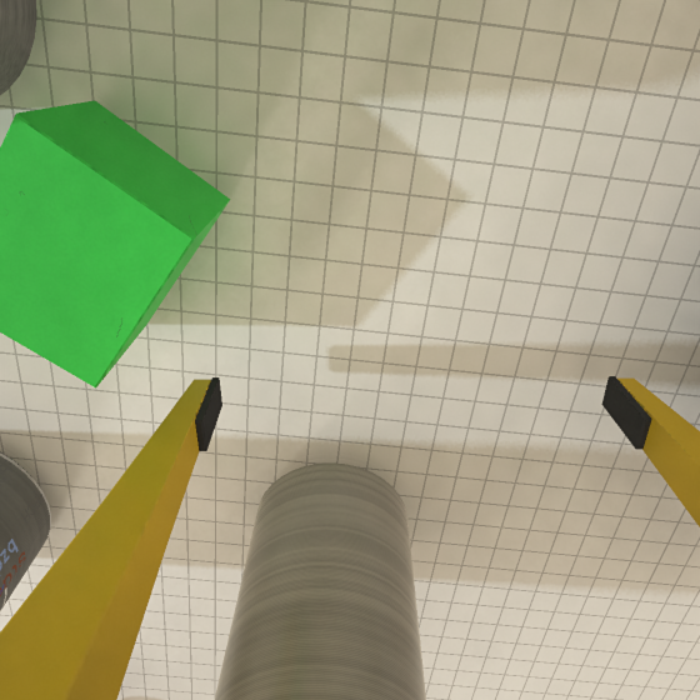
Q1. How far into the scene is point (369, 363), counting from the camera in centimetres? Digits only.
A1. 15.9

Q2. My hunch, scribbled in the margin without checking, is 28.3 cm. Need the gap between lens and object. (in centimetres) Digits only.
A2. 15.9

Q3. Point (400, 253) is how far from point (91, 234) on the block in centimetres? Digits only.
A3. 7.2

